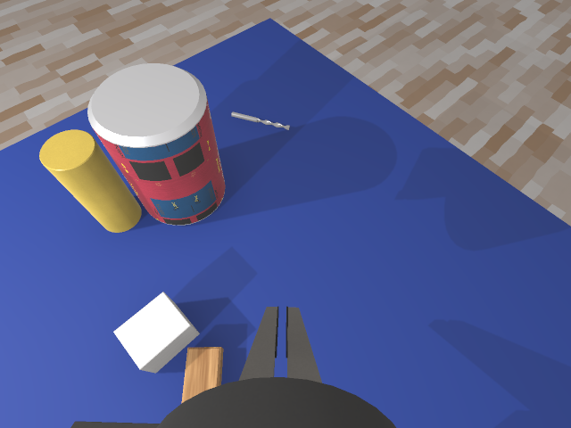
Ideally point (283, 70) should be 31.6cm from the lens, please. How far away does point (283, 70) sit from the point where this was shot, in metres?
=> 0.393 meters
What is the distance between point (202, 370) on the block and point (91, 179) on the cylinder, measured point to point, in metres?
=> 0.147 meters
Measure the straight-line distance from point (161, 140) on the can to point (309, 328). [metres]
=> 0.169 meters
